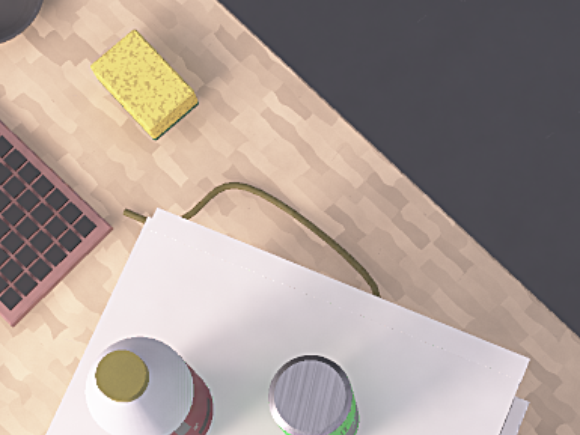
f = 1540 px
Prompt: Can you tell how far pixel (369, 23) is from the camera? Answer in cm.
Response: 245 cm

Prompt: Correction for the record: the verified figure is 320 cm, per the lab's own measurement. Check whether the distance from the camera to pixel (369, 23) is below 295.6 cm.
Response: nope

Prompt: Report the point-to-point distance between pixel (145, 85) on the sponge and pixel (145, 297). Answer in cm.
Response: 50.8 cm

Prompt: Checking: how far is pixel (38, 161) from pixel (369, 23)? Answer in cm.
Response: 138.9 cm

